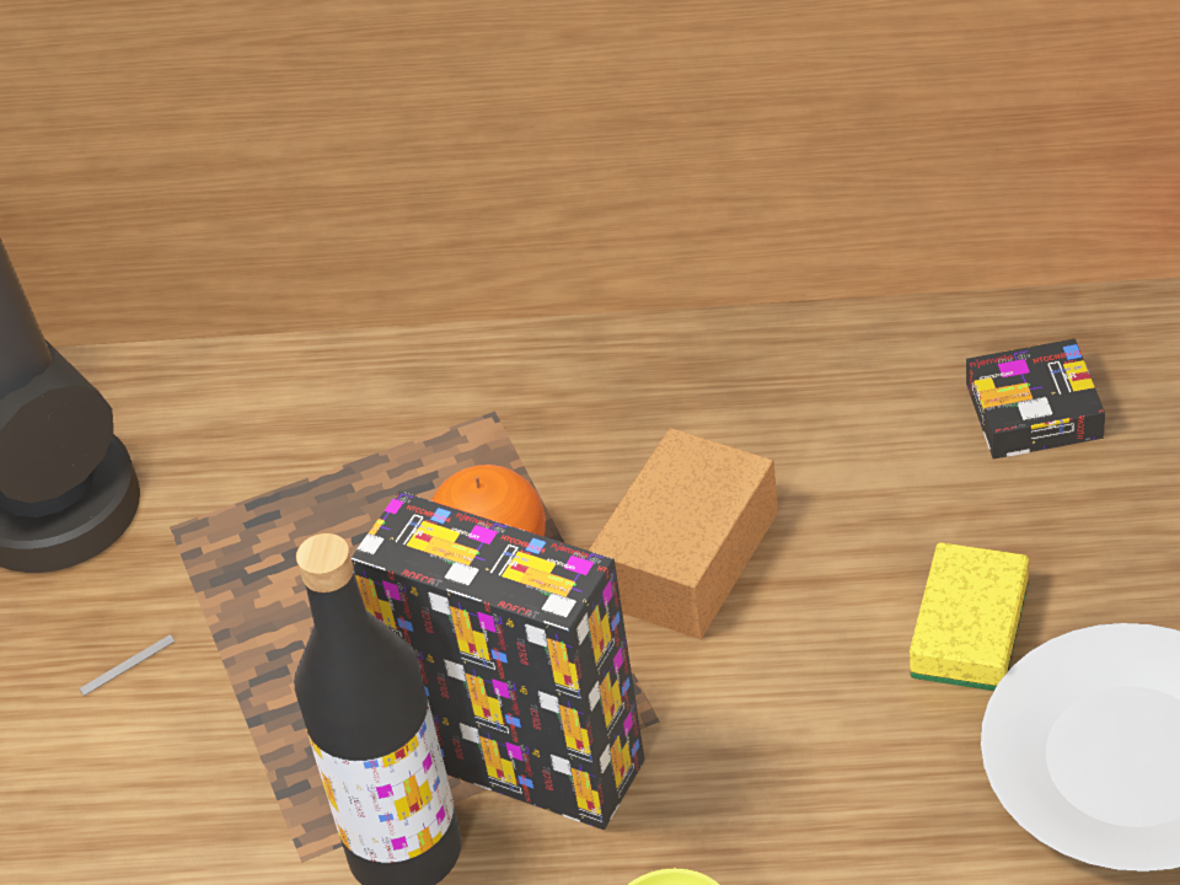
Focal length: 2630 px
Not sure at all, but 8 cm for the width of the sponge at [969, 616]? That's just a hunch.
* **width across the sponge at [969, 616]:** 7 cm
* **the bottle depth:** 158 cm
